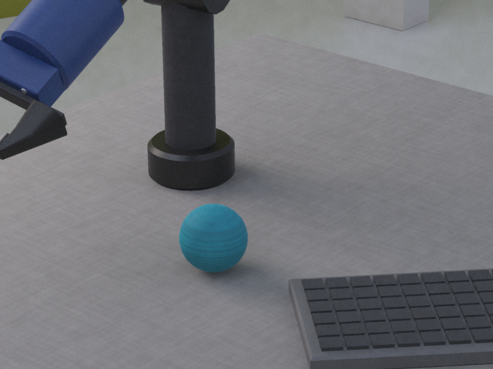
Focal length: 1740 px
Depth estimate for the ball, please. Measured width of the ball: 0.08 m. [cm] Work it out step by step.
Physical size: about 8.0 cm (your figure)
Edge pixels: (179, 238), (247, 238)
Size in the image = 247 - 179 = 68 px
Depth = focal length * physical size / size in the image = 1740 * 8.0 / 68 = 204.7 cm
